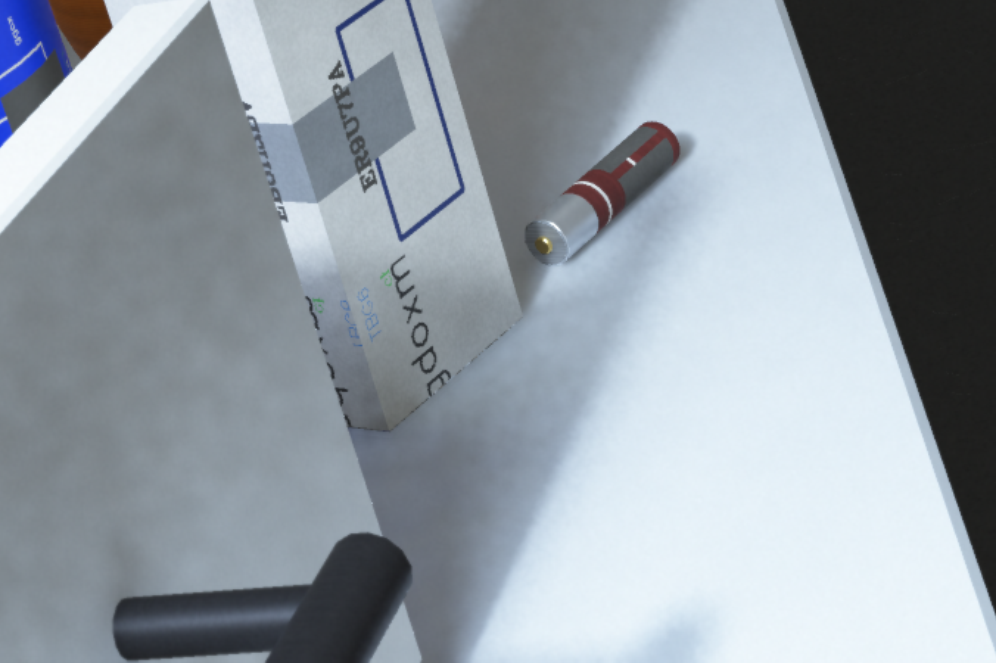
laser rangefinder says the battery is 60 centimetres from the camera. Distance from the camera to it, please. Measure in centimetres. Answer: 60cm
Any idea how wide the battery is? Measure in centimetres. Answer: 1cm
